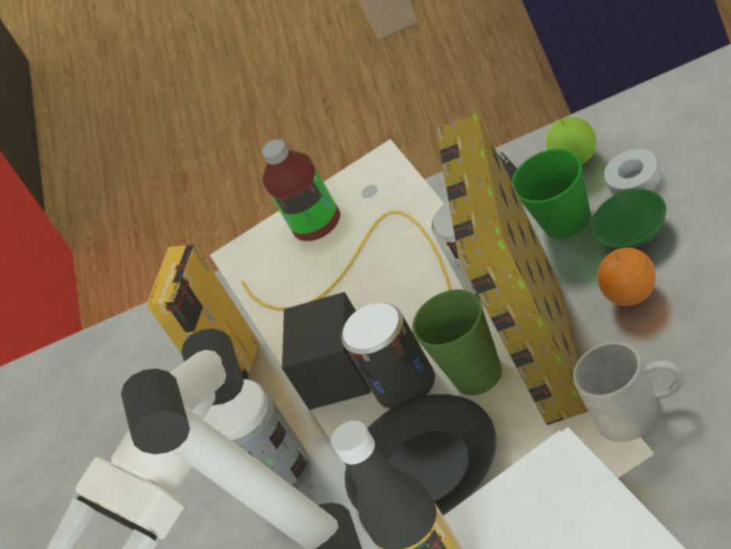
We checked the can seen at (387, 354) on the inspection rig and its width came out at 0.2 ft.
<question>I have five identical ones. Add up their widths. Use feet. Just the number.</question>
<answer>1</answer>
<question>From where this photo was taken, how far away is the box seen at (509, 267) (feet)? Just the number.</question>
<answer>5.7</answer>
